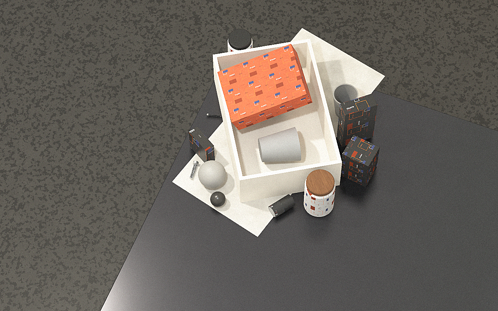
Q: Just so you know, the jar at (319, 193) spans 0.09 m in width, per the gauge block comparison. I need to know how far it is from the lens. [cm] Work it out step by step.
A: Actual size ≈ 9.0 cm (given)
Edges: (304, 192), (334, 193)
Size in pixels = √((334 − 304)² + (193 − 192)²) = 30 px
Focal length ≈ 1320 px
Depth = focal length × actual size / size in pixels = 1320 × 9.0 / 30 = 396.0 cm
